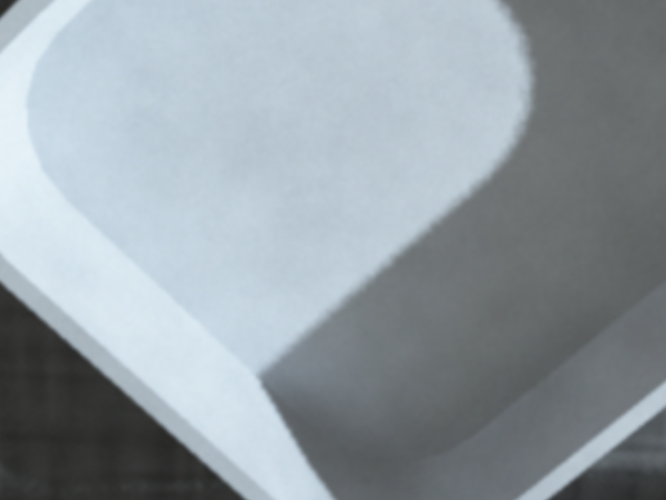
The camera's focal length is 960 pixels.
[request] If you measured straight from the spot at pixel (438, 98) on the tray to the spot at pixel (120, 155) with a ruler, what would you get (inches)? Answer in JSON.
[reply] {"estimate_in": 3}
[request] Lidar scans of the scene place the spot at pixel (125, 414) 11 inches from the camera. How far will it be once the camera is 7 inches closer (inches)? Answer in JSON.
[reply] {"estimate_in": 4}
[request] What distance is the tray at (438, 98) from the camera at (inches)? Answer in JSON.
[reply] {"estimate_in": 9}
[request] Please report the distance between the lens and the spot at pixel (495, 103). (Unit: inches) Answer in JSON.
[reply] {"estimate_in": 9}
